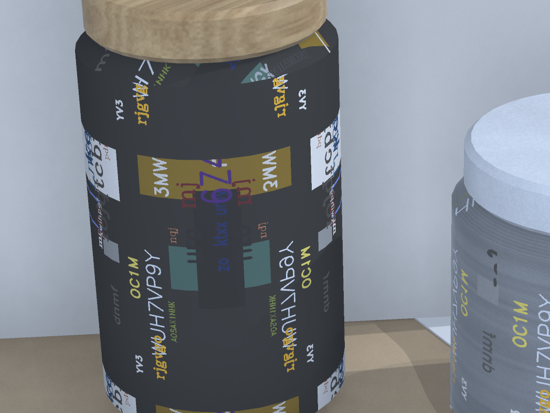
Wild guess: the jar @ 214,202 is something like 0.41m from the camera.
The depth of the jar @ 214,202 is 0.504m.
